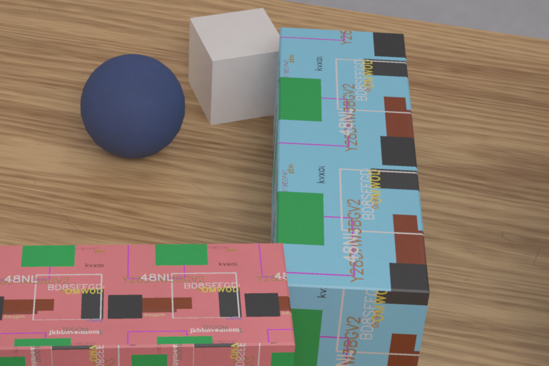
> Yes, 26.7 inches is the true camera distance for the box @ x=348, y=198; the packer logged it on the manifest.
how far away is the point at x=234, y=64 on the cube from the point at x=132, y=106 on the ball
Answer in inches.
~2.9 inches.
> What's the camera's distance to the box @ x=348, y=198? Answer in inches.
26.7 inches.
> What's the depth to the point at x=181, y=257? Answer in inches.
~23.1 inches.
